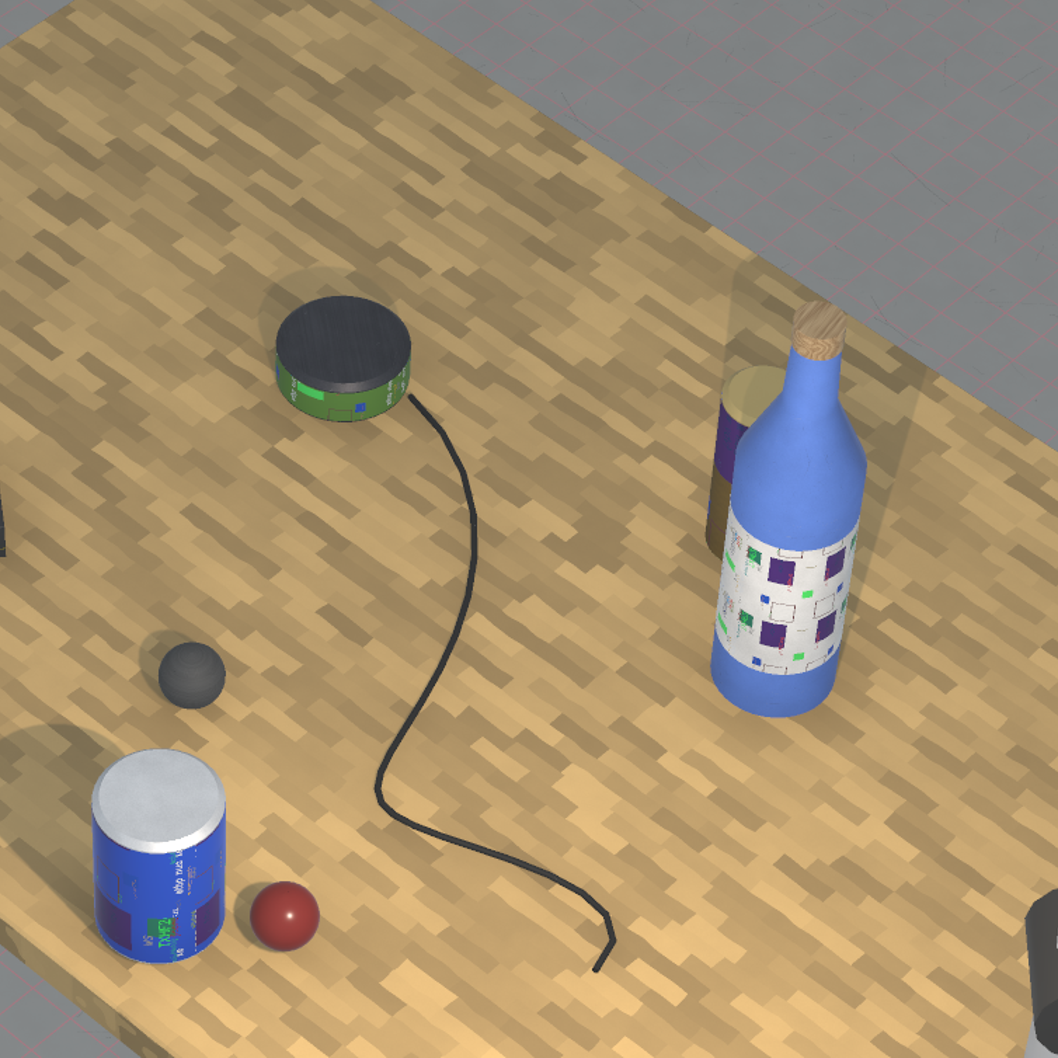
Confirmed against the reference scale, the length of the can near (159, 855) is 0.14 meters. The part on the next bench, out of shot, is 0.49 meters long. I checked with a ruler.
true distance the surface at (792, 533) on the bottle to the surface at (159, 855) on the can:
0.46 meters
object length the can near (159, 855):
0.14 meters
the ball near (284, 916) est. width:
0.04 meters
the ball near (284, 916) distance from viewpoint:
2.97 meters
